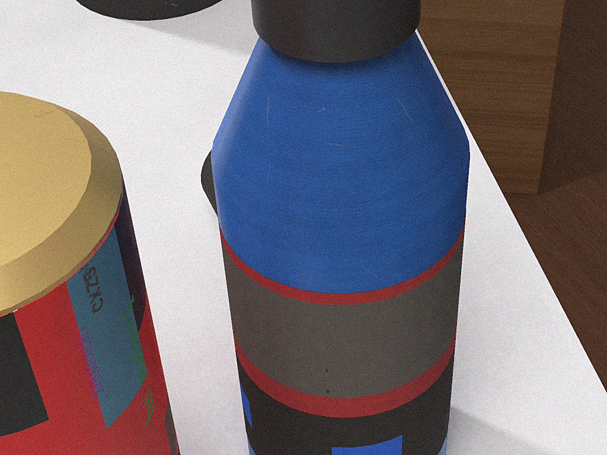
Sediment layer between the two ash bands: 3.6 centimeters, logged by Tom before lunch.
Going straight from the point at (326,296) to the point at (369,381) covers 2.8 centimeters.
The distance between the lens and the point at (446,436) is 27.7 centimeters.
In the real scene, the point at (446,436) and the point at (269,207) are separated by 10.1 centimeters, point to point.
